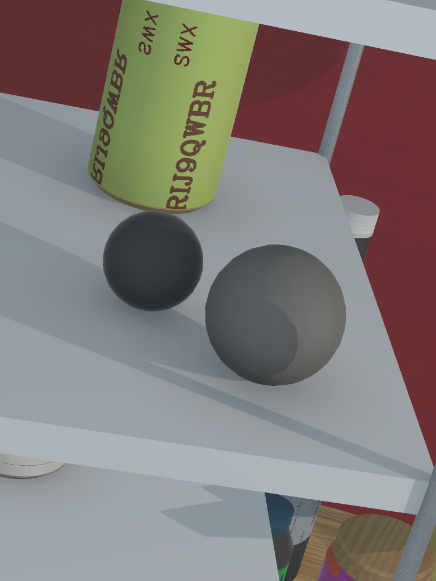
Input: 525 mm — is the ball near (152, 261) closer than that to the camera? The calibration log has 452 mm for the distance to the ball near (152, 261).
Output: Yes
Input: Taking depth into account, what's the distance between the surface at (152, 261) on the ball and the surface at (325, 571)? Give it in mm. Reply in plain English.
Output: From the surface at (152, 261) on the ball to the surface at (325, 571) it is 280 mm.
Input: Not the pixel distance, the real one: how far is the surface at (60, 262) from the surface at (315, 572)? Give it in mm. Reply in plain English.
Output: A straight line from the surface at (60, 262) to the surface at (315, 572) would be 408 mm long.
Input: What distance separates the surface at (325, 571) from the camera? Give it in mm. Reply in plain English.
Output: The range from the camera to the surface at (325, 571) is 683 mm.
